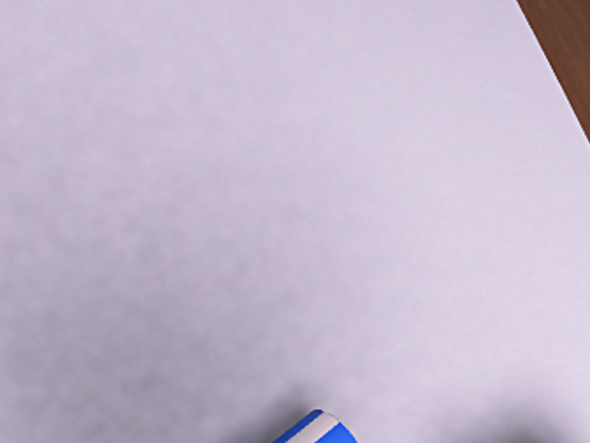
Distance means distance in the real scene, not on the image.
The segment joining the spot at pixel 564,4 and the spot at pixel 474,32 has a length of 1.712 metres.
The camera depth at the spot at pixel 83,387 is 0.21 metres.
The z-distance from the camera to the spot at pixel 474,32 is 0.349 metres.
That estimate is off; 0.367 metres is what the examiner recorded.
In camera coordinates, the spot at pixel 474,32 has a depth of 0.367 metres.
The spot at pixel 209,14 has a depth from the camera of 0.339 metres.
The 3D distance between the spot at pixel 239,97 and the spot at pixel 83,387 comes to 0.141 metres.
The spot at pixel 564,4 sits 1.958 metres from the camera.
